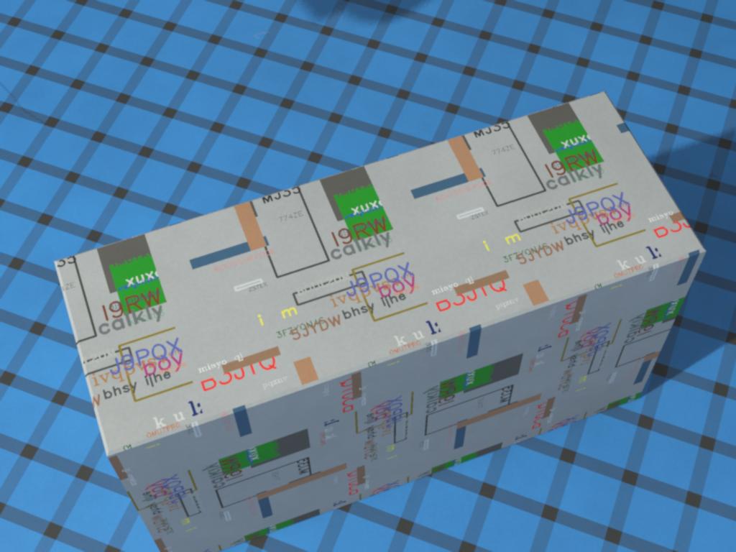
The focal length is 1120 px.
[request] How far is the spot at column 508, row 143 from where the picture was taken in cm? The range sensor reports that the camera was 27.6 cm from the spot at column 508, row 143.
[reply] 27.6 cm
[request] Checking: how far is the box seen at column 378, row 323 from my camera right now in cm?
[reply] 25 cm
